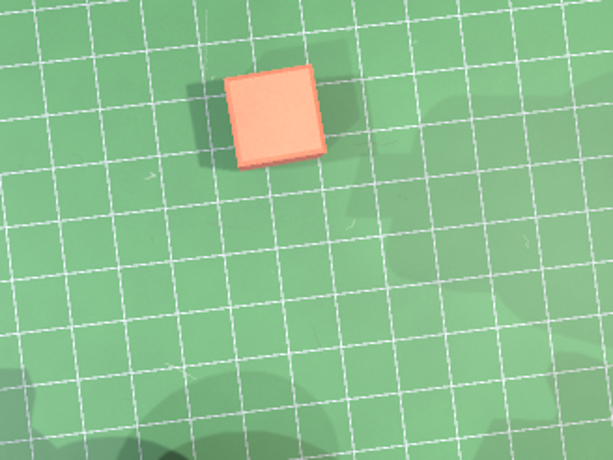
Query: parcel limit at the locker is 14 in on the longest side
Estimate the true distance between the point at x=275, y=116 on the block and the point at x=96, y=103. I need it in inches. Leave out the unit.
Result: 2.5
